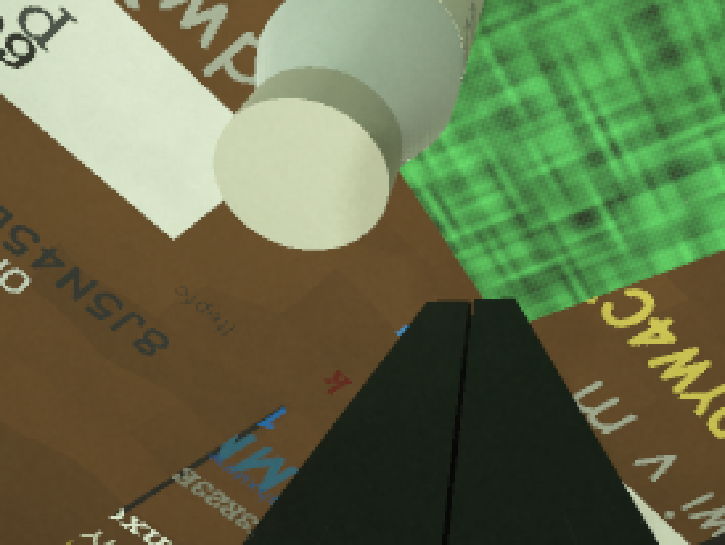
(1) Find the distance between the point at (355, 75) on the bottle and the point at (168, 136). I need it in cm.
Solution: 17.5 cm
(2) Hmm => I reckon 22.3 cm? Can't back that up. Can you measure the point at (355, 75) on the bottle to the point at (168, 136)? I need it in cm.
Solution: 17.5 cm
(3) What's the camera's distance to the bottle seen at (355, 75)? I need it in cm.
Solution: 14.5 cm
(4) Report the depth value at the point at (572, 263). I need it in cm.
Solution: 30.2 cm
